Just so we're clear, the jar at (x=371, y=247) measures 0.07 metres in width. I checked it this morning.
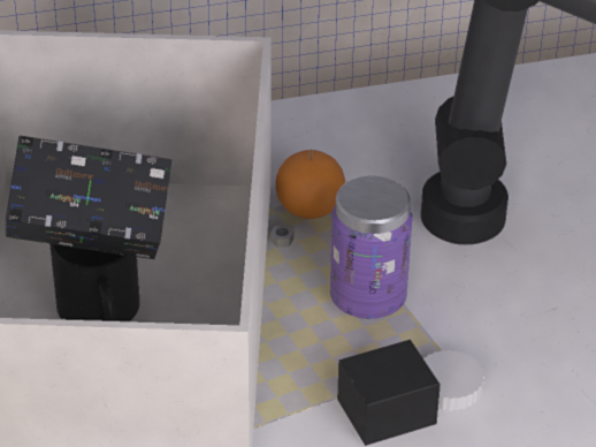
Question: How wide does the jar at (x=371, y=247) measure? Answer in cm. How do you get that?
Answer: Real size: about 7.0 cm, as given
So the width is 7.0 cm.
